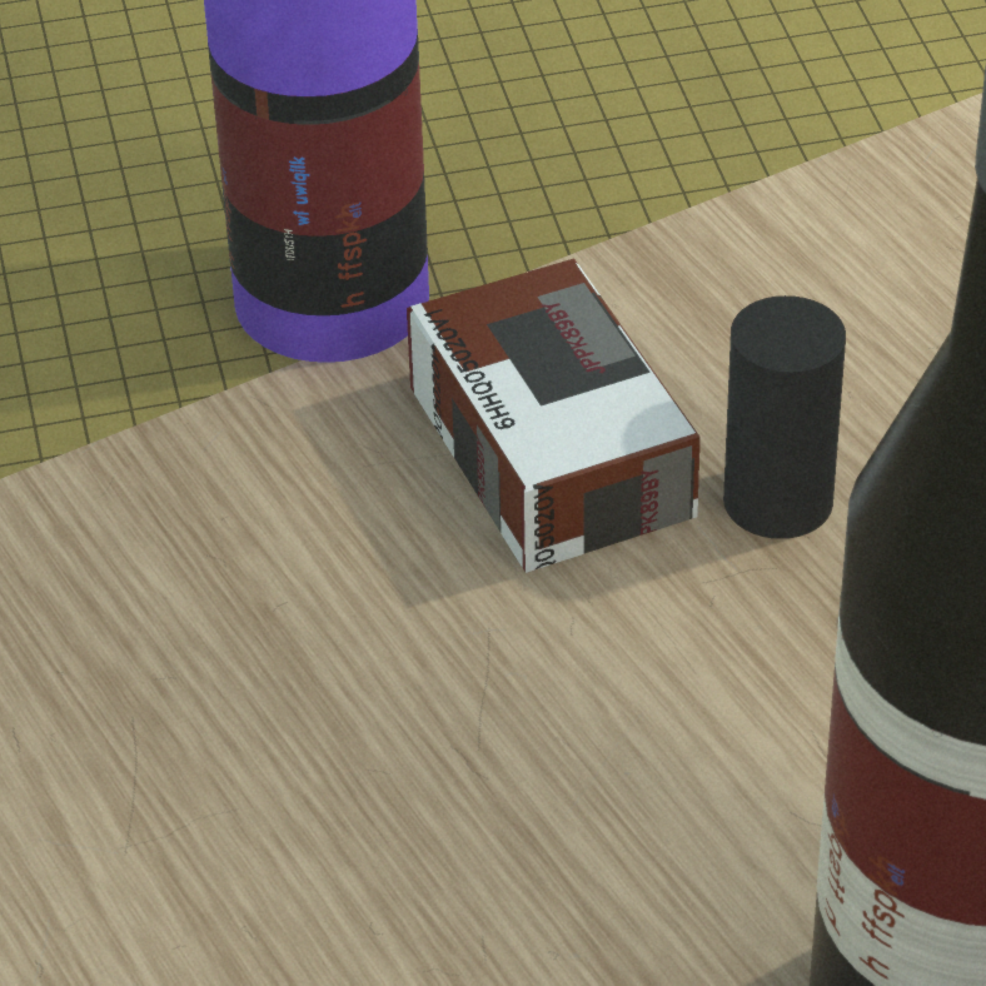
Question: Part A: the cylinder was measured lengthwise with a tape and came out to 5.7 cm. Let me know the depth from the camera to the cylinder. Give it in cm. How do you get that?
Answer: Actual size ≈ 5.7 cm, as given
Opposite edges: (774, 537), (791, 296)
Size in the image = sqrt((791 - 774)^2 + (537 - 296)^2) = 242 px
Focal length ≈ 3170 px
Distance from the camera = focal length * actual size / size in the image = 3170 * 5.7 / 242 = 74.7 cm
